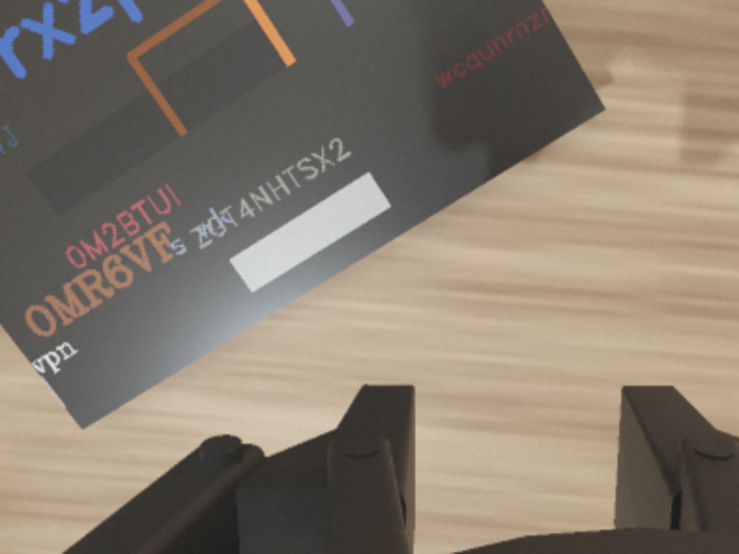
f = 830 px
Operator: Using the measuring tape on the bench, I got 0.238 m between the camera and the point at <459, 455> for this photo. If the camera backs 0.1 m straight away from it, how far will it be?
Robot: 0.338 m
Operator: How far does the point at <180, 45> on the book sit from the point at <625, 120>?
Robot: approx. 0.112 m
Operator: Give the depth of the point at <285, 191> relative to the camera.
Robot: approx. 0.21 m
